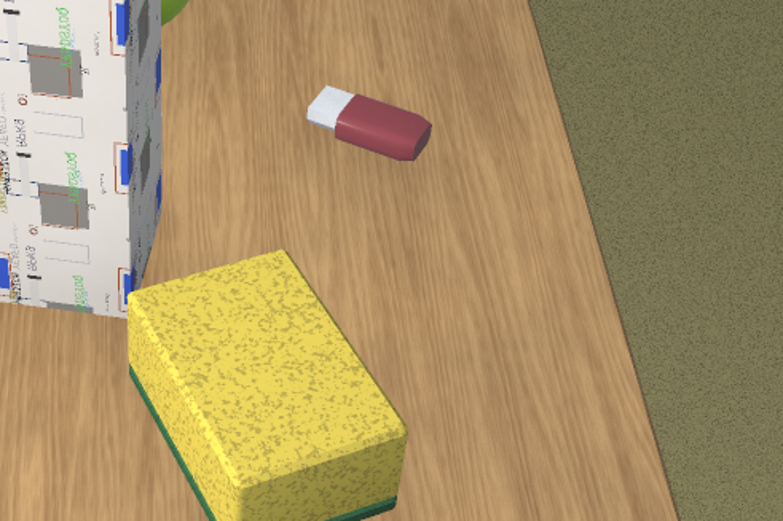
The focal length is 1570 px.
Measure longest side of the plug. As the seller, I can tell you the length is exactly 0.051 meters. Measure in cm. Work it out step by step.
True size = 5.1 cm (given)
Answer: 5.1 cm
